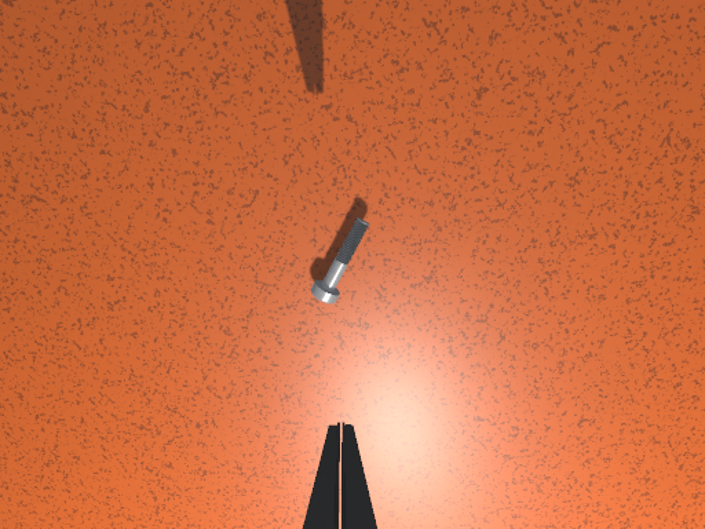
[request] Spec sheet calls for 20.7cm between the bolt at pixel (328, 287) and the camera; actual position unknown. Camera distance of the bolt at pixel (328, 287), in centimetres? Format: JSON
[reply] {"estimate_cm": 23.1}
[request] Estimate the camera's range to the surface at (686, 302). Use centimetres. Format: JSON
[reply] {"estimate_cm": 23.9}
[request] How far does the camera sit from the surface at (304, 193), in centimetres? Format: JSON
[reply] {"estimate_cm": 23.1}
